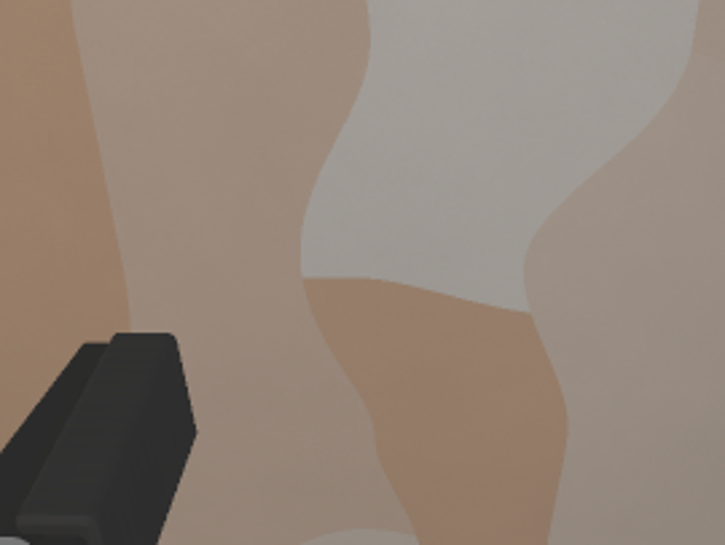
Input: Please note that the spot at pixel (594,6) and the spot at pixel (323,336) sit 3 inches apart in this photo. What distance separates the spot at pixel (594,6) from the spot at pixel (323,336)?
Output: 3 inches
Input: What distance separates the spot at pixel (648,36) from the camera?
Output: 5.3 inches
